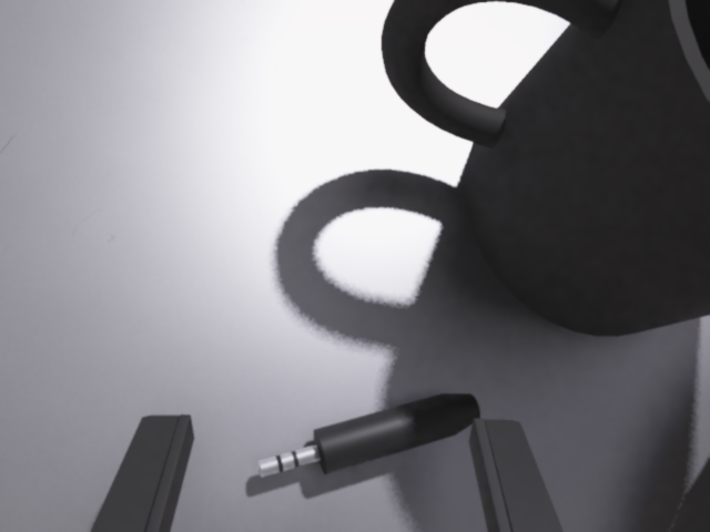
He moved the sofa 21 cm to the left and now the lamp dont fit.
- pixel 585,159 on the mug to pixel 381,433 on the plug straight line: 7 cm.
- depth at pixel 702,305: 13 cm.
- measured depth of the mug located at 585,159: 12 cm.
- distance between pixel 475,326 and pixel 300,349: 5 cm.
